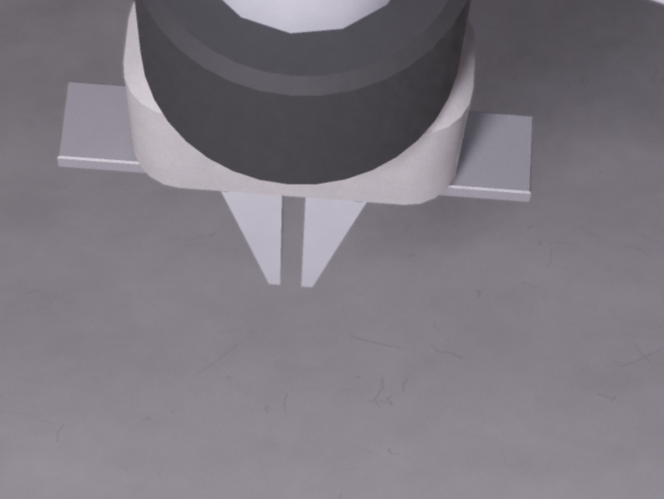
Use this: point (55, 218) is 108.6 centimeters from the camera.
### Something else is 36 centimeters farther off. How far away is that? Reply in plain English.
Going by the figure you gave, it's 144.6 centimeters.

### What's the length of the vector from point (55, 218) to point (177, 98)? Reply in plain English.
It comes to 55.5 centimeters.

